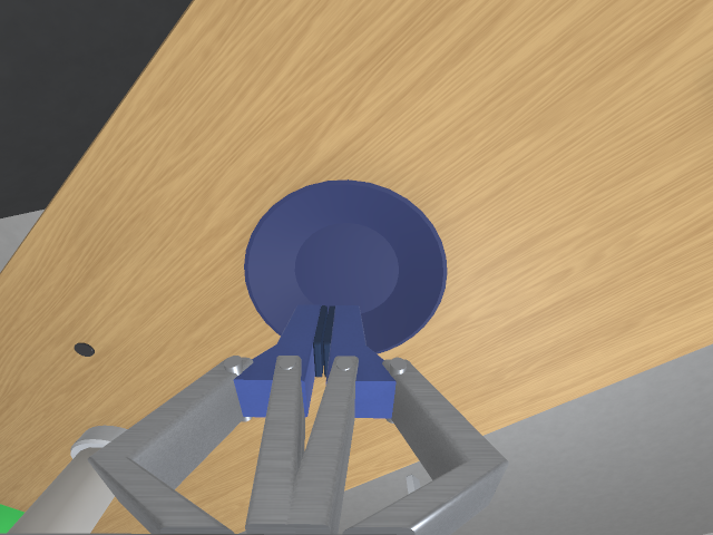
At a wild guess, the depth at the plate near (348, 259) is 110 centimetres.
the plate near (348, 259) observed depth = 21.5 centimetres.
